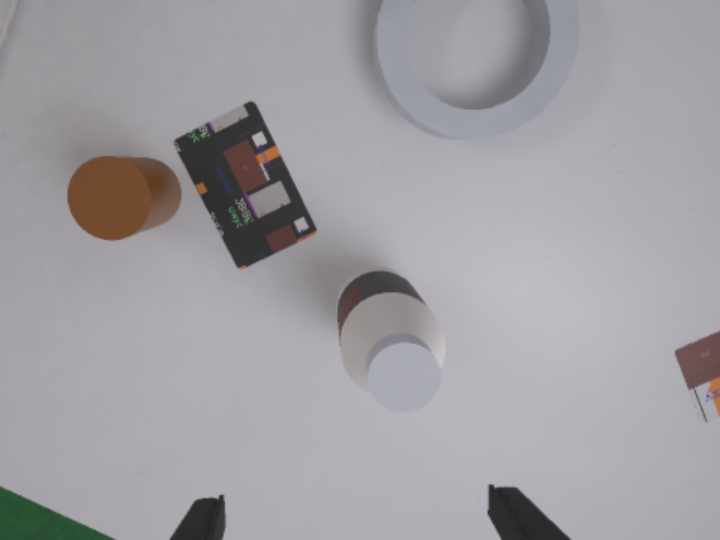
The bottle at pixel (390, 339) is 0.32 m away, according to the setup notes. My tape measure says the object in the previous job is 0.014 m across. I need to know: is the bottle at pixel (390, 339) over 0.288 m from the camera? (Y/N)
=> Y
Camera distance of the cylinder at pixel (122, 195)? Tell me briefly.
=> It's 0.365 m away.
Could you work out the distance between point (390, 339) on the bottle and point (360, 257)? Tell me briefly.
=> Straight line: 0.155 m.
